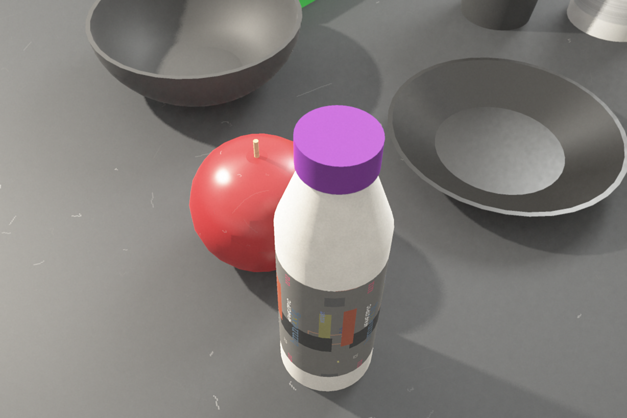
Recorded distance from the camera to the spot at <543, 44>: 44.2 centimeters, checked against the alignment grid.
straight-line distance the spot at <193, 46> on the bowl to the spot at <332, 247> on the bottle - 27.8 centimeters.
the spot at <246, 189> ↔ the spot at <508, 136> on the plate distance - 18.3 centimeters.
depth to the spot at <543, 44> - 44.2 centimeters.
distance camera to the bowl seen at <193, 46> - 42.8 centimeters.
